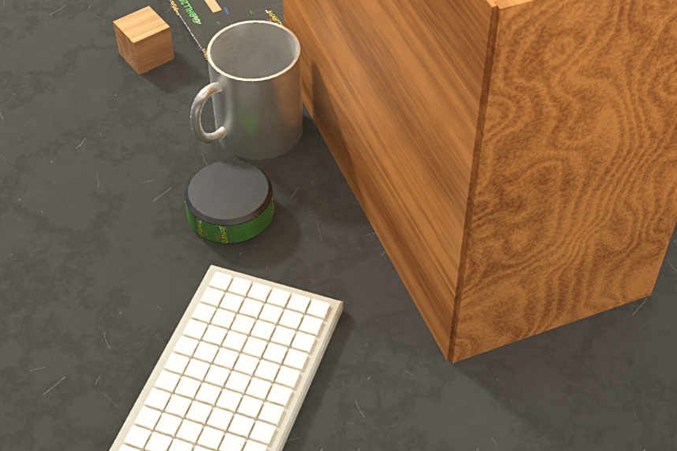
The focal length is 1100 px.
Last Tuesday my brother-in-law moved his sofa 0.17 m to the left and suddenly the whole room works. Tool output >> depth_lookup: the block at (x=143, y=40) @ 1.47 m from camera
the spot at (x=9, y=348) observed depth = 1.21 m
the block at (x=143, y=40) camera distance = 1.47 m
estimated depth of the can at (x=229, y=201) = 1.29 m
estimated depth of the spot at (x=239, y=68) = 1.42 m
